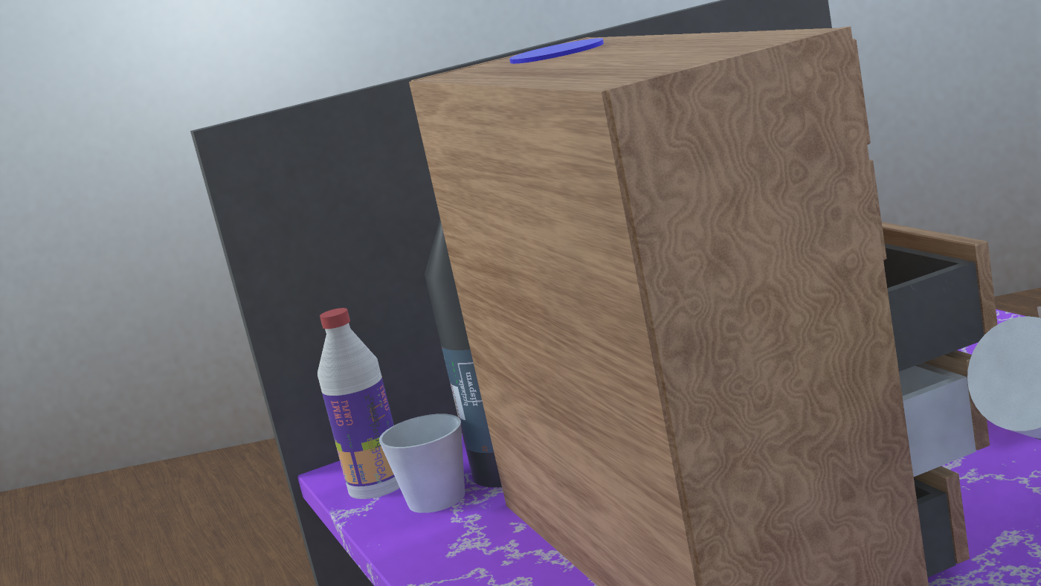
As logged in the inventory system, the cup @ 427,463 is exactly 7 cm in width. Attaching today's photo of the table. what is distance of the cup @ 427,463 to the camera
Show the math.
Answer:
True size ~ 7.0 cm, as given
Edge pixels: (394, 475), (462, 452)
Size in the image = sqrt((462 - 394)**2 + (475 - 452)**2) = 72 px
Focal length ~ 1280 px
Depth = focal length * true size / size in the image = 1280 * 7.0 / 72 = 124.4 cm
